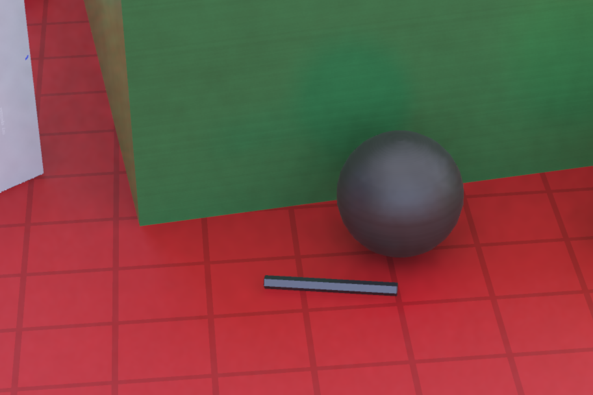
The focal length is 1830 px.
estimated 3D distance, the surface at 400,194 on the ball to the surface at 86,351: 176 mm
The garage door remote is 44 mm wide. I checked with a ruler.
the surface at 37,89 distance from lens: 1130 mm
